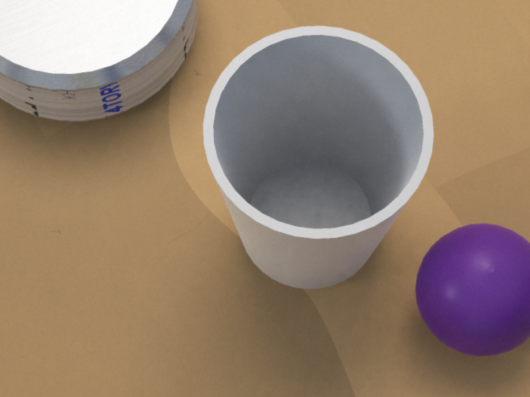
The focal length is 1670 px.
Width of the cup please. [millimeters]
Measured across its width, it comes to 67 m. Roughly 67 mm. The 67 m figure must have the wrong number or unit.
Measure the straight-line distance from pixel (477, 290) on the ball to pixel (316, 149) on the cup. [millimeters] I get 81 mm.
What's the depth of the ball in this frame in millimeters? It's 519 mm away.
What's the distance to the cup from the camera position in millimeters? About 566 mm from the camera.
